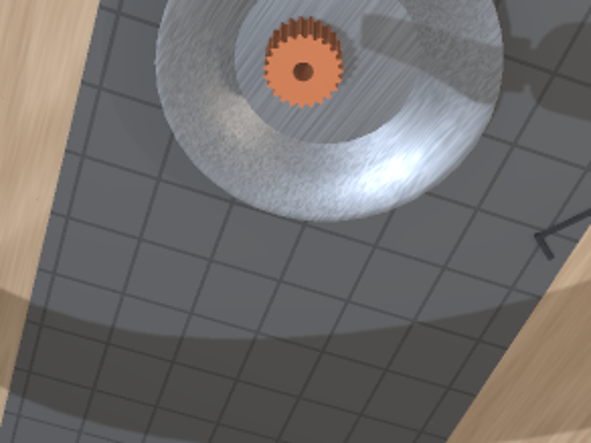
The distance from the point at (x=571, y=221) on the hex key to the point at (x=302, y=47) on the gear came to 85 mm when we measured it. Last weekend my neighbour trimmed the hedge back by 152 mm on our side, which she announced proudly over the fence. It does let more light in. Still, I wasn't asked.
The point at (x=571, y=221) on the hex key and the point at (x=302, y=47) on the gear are 85 mm apart.
